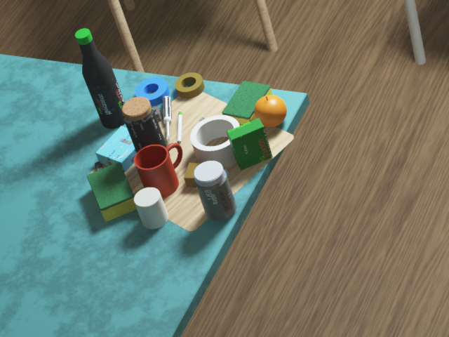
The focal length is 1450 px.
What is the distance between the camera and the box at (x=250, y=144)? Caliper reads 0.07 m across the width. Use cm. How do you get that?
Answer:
Actual size ≈ 7.0 cm (as stated)
Edge pixels: (233, 151), (267, 137)
Size in pixels = √((267 − 233)² + (151 − 137)²) = 37 px
Depth = focal length × actual size ÷ size in pixels = 1450 × 7.0 ÷ 37 = 274.3 cm
